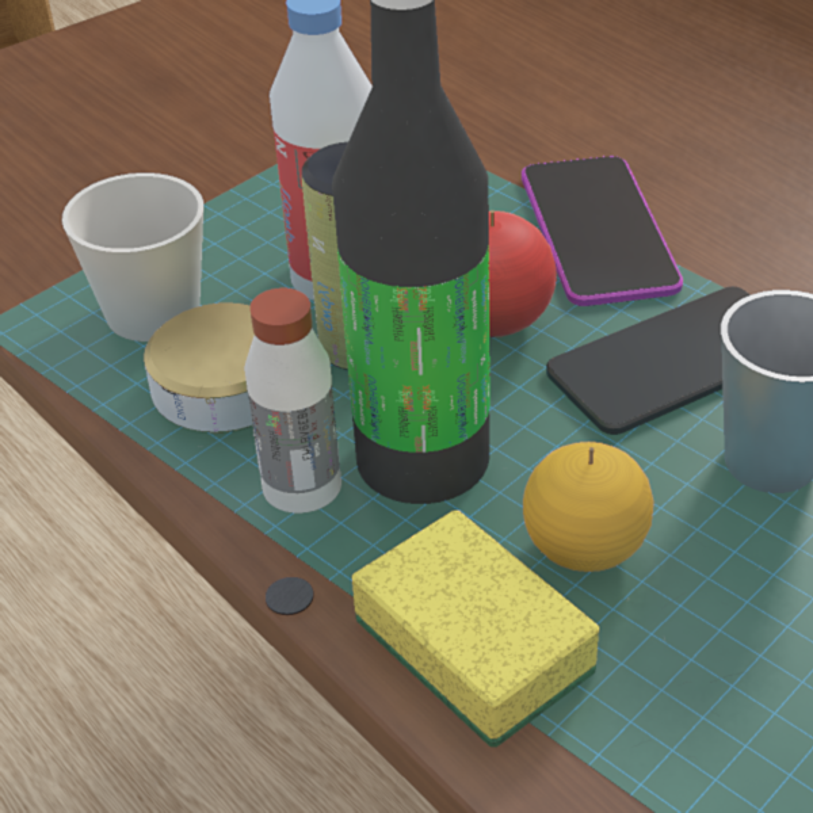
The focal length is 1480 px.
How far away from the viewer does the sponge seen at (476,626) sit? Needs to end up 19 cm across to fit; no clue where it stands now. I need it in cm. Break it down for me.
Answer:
True size ≈ 7.5 cm
Endpoints: (420, 680), (526, 567)
Size in the image = √((526 − 420)² + (680 − 567)²) = 155 px
Depth = focal length × true size / size in the image = 1480 × 7.5 / 155 = 71.6 cm
